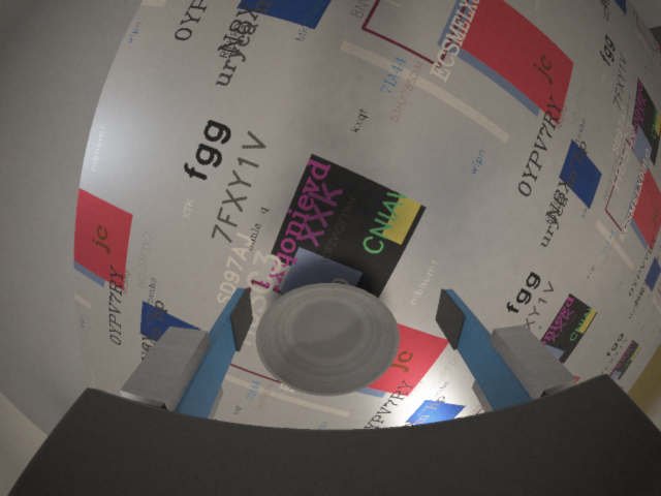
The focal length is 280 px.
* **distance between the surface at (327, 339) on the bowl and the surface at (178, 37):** 24.6 centimetres
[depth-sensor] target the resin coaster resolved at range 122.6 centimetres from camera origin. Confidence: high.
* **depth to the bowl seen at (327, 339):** 20.2 centimetres
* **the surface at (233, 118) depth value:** 15.7 centimetres
